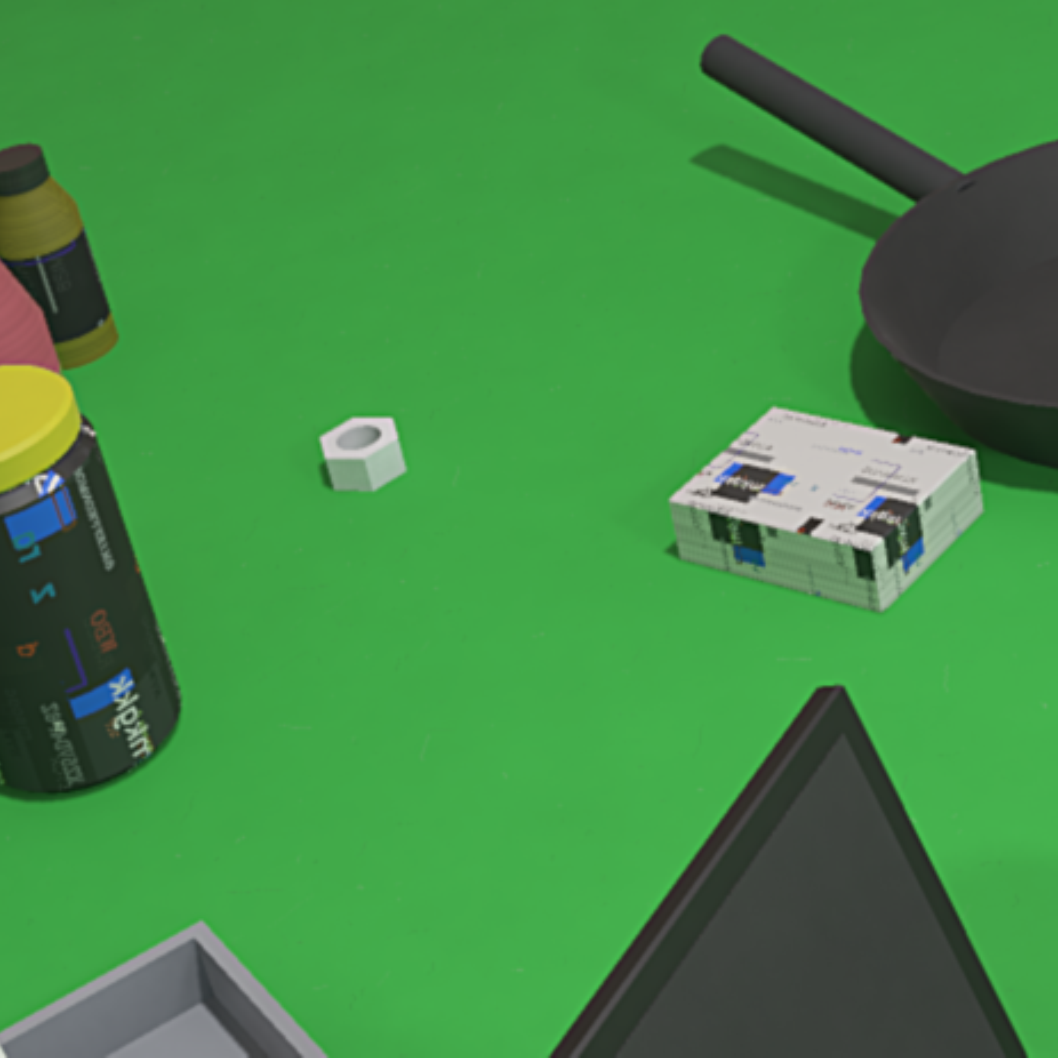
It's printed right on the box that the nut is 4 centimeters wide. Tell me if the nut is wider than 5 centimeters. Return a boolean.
False
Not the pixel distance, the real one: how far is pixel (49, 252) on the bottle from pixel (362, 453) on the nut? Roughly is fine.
I get 29 centimeters.
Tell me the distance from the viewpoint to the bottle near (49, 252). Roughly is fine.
Depth: 167 centimeters.
